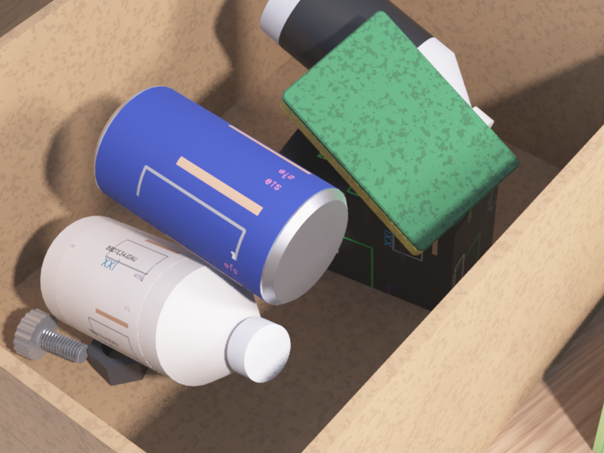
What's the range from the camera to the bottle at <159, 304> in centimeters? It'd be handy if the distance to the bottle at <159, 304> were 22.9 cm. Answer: 63.7 cm.
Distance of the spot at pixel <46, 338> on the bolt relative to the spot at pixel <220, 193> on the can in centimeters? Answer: 18.2 cm.
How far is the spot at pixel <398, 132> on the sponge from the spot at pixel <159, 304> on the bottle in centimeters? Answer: 15.6 cm.
